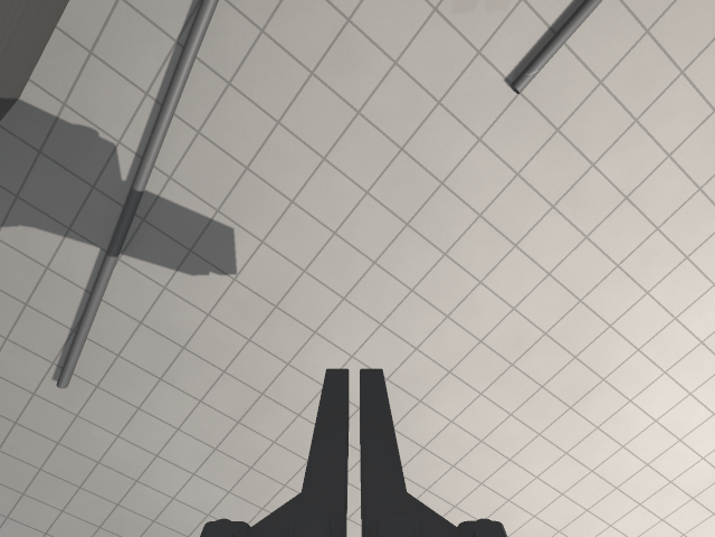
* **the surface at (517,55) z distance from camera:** 146 mm
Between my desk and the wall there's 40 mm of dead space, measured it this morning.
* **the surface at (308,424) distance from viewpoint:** 203 mm
